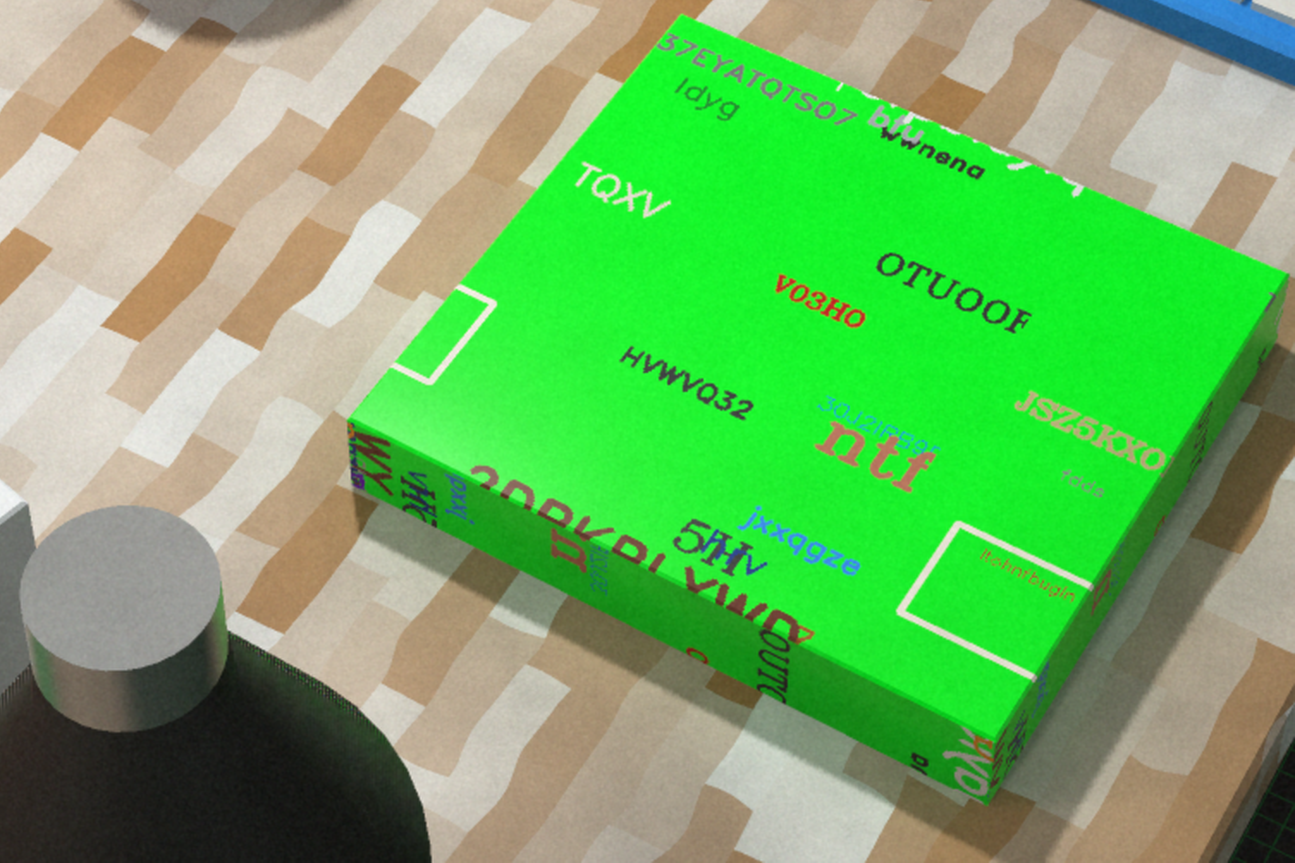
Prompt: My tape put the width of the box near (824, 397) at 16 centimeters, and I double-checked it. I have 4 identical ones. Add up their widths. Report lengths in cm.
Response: That comes to 64 centimeters.

